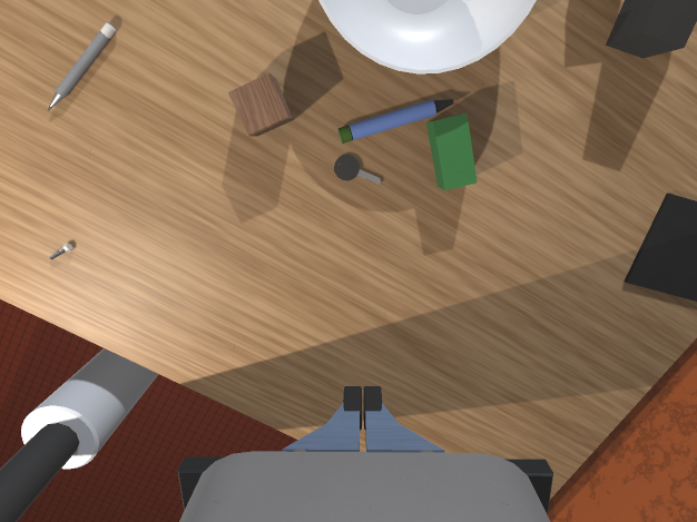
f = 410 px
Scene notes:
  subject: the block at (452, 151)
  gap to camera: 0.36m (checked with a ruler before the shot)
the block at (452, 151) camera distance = 0.36m
